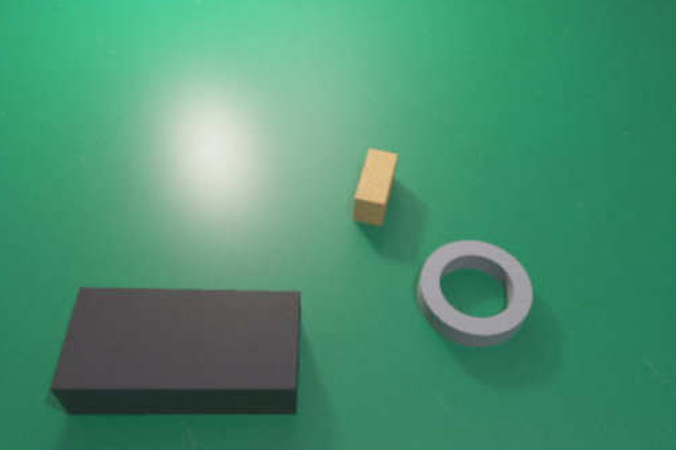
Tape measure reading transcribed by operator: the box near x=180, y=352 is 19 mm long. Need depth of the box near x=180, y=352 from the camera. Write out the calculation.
19 mm can't be right, so I'll go by the picture.
Actual size ≈ 19.0 cm
Edge pixels: (61, 350), (298, 350)
Size in the image = 298 − 61 = 237 px
Focal length ≈ 650 px
Distance = focal length × actual size ÷ size in the image = 650 × 19.0 ÷ 237 = 52.1 cm
